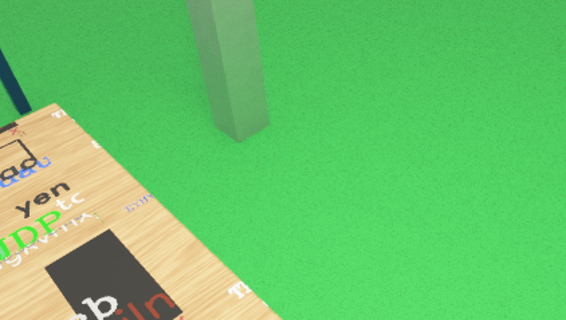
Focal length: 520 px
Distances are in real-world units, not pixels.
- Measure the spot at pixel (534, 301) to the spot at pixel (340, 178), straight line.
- 0.69 m
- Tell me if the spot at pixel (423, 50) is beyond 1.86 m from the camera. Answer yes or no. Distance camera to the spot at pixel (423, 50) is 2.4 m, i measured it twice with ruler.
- yes
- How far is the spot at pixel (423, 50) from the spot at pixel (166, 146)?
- 1.24 m
